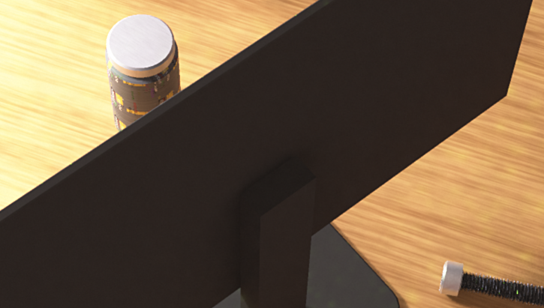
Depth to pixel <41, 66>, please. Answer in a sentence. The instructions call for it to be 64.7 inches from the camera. The scene depth at pixel <41, 66> is 63 inches.
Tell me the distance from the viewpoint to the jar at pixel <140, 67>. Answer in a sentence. The jar at pixel <140, 67> has a depth from the camera of 56.6 inches.
